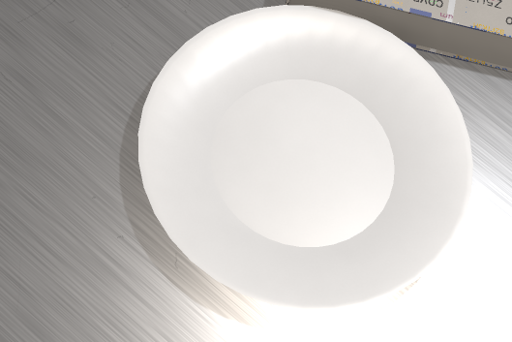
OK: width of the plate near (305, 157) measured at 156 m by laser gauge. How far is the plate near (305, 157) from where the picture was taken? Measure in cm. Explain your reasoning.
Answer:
156 m can't be right, so I'll go by the picture.
Actual size ≈ 15.6 cm
Opposite edges: (138, 157), (471, 157)
Apparent size = 471 - 138 = 333 px
Focal length ≈ 1020 px
Depth = focal length × actual size / apparent size = 1020 × 15.6 / 333 = 47.8 cm
